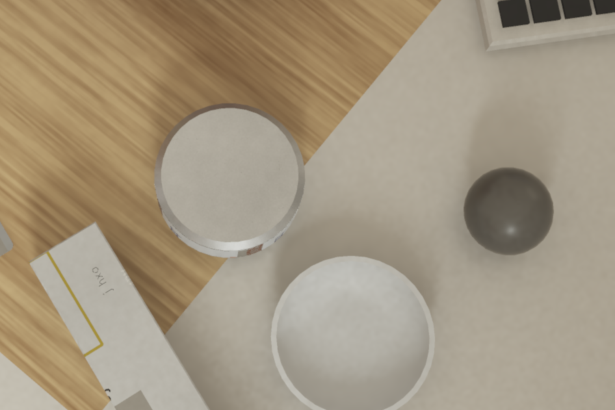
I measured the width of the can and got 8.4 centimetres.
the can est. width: 8.4 centimetres
